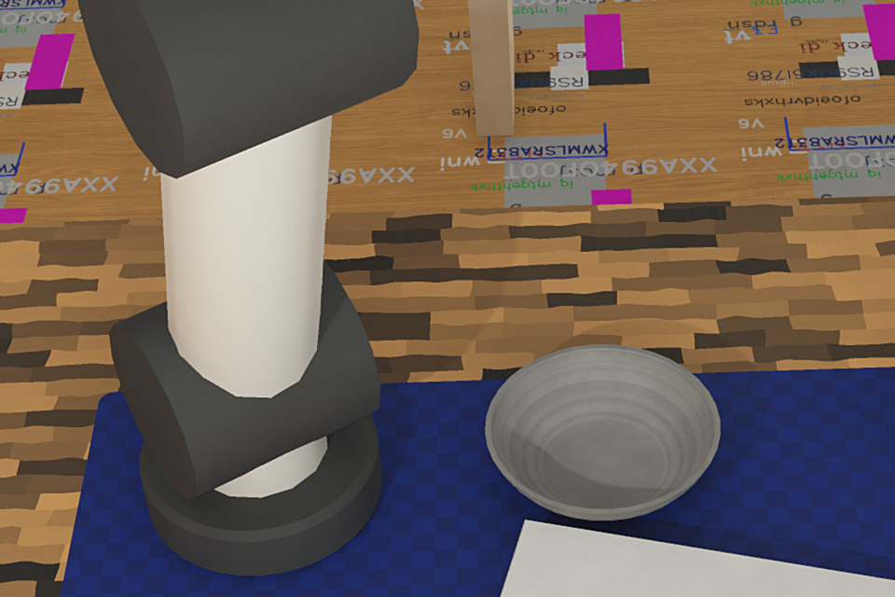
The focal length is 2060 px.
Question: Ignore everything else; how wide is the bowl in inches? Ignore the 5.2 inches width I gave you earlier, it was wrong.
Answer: 4.9 inches

